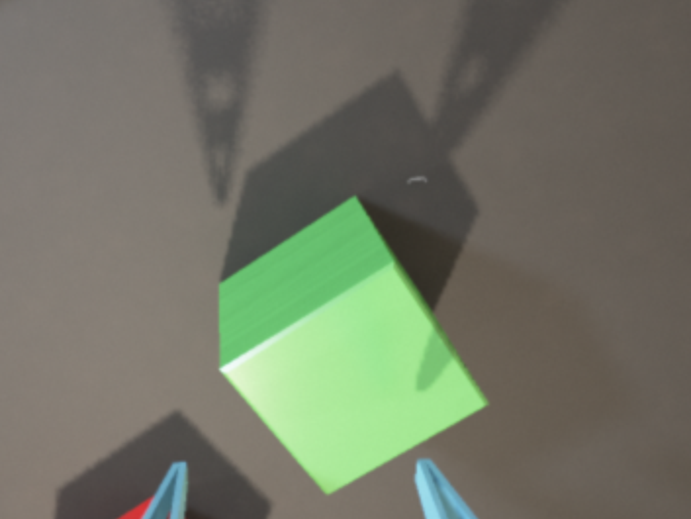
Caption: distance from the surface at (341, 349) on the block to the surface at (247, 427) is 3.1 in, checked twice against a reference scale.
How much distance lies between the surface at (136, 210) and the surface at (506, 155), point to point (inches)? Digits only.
4.2

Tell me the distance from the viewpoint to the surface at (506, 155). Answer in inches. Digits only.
7.9

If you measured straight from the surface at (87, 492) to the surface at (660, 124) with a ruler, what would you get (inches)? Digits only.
8.4

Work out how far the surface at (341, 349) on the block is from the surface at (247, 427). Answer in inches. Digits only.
3.1

